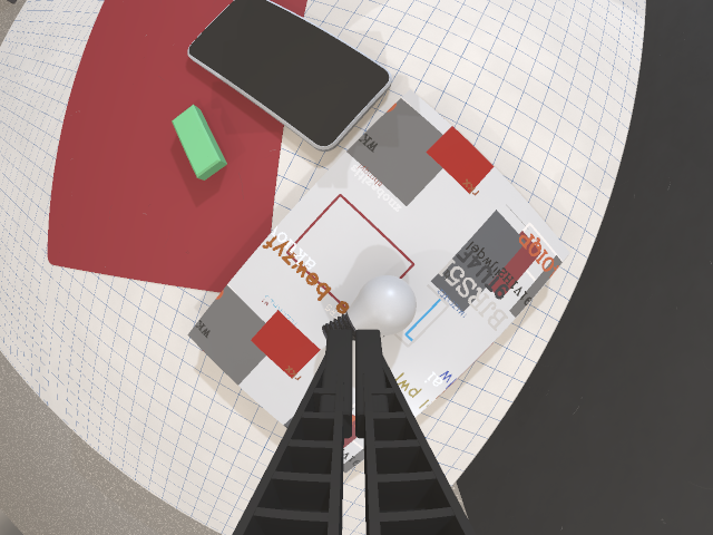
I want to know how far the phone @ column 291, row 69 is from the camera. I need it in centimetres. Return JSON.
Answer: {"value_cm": 20.4}
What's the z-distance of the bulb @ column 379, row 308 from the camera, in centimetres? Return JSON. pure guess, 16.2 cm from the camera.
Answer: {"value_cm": 16.8}
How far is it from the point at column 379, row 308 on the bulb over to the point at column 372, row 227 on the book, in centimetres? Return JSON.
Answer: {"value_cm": 5.3}
